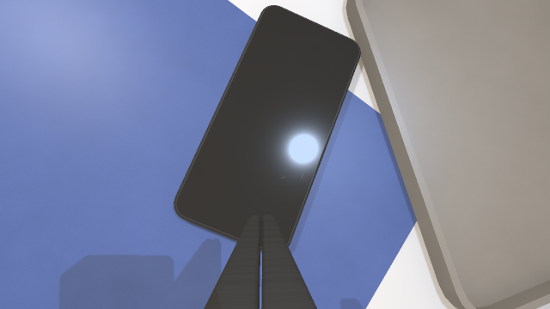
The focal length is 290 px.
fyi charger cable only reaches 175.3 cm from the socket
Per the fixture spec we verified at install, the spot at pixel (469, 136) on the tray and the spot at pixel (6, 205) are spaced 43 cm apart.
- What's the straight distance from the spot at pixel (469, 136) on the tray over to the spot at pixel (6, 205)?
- 43 cm.
